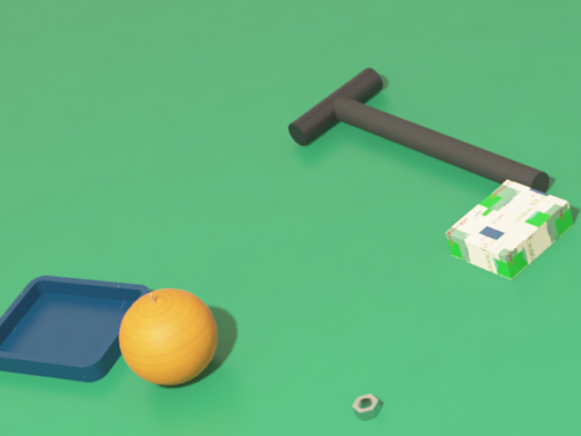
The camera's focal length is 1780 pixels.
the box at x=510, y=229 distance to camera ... 5.1 ft
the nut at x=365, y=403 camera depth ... 4.8 ft
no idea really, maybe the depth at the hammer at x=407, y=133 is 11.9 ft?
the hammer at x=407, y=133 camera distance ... 5.7 ft
